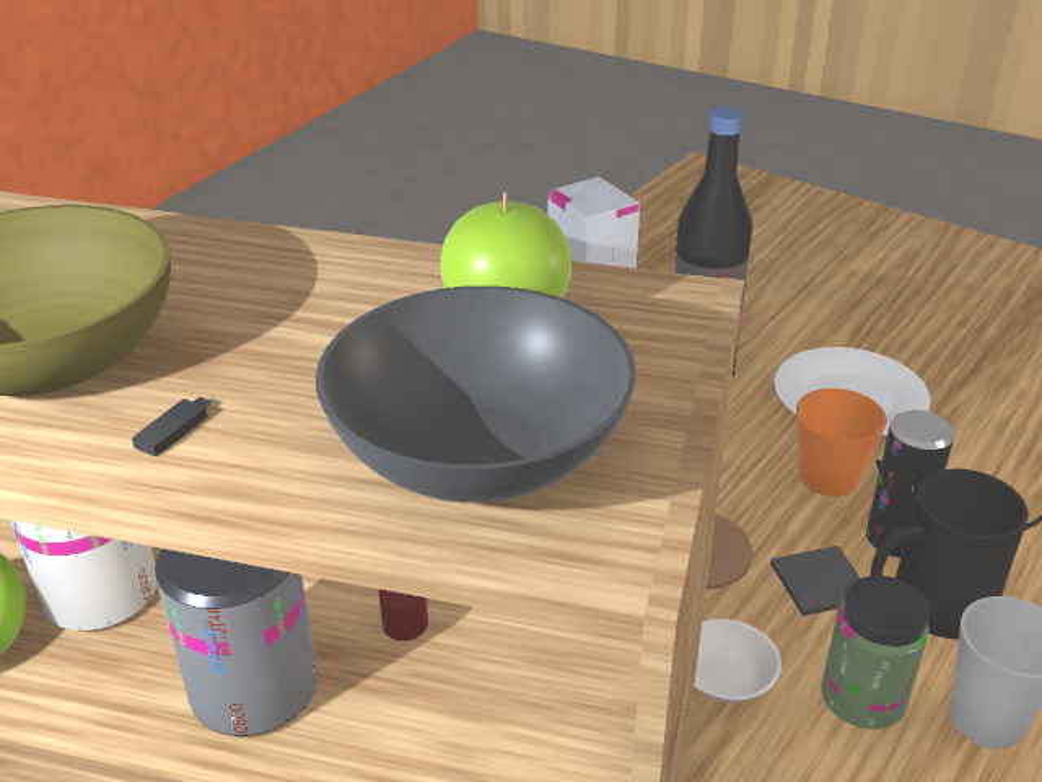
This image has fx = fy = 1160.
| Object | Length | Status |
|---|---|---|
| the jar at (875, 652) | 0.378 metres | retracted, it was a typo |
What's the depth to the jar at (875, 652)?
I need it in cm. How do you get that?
Physical size ~ 11.7 cm
Edges: (853, 723), (895, 579)
Size in pixels = sqrt((895 - 853)**2 + (723 - 579)**2) = 150 px
Distance = focal length * physical size / size in pixels = 1160 * 11.7 / 150 = 90.5 cm
